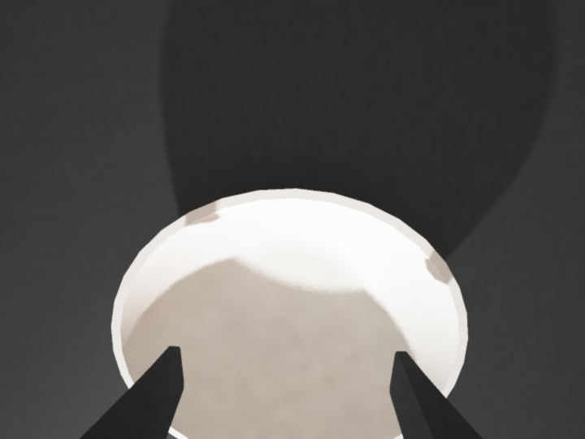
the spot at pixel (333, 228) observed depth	12.9 cm
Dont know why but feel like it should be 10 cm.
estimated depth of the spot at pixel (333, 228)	12.9 cm
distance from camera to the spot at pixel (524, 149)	12.8 cm
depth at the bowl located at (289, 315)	15.2 cm
